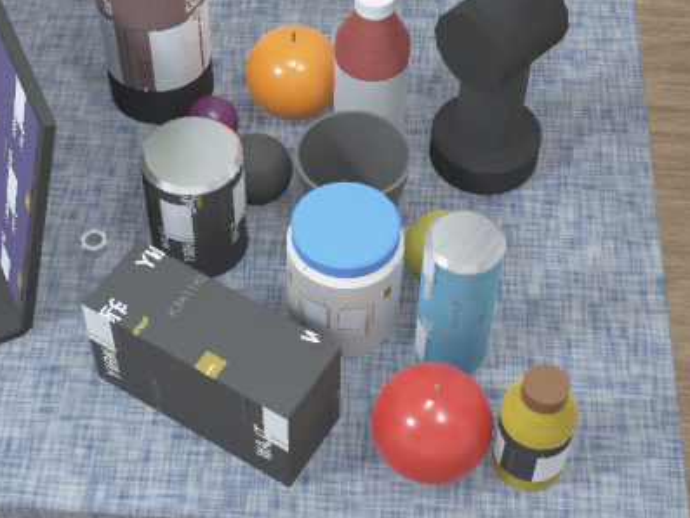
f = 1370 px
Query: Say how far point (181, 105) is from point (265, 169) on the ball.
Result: From point (265, 169) on the ball to point (181, 105) it is 0.123 meters.
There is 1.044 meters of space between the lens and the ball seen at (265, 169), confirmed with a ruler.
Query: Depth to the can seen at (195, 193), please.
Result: The distance between the lens and the can seen at (195, 193) is 0.955 meters.
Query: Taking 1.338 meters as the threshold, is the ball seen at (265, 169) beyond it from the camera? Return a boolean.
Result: False
